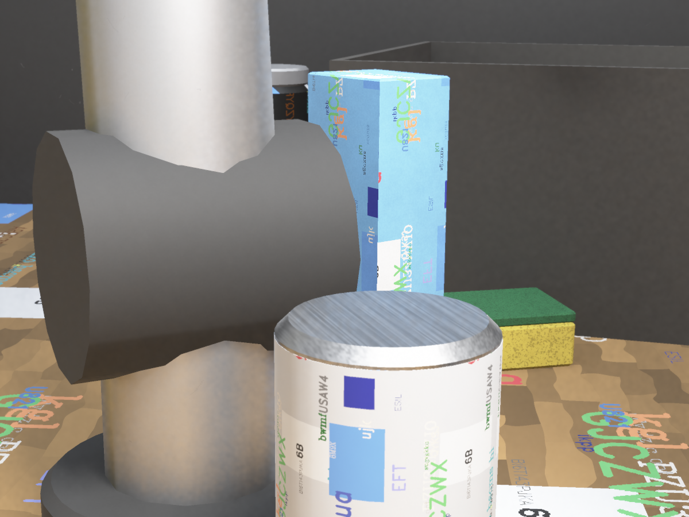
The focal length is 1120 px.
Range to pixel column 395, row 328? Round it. Close to 12 inches.
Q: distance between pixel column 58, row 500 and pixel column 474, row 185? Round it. Around 15 inches, point to point.
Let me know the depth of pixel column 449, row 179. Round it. Its depth is about 28 inches.
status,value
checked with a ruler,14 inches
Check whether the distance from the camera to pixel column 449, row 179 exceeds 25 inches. No
